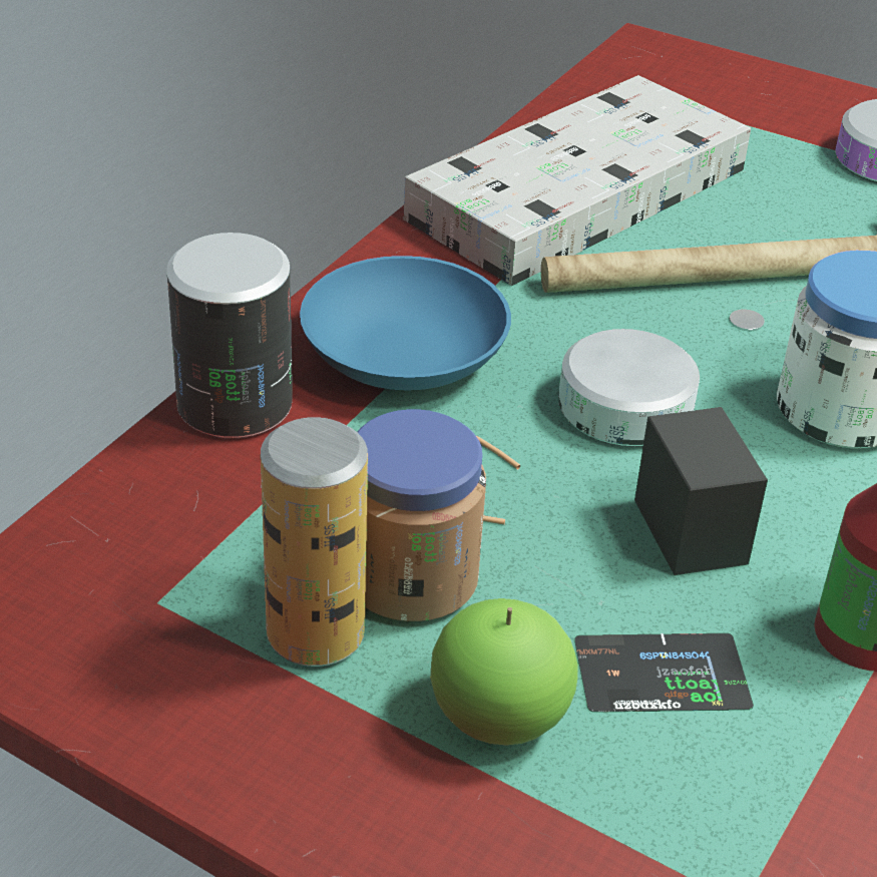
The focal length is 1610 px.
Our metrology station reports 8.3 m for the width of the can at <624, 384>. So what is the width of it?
I think there's been a mix-up: it looks like 8.3 cm, not 8.3 m.
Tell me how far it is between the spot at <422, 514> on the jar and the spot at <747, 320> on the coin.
around 37.9 cm
